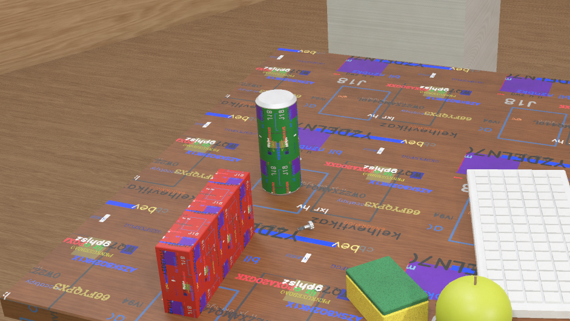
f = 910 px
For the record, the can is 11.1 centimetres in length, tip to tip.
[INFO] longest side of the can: 11.1 centimetres
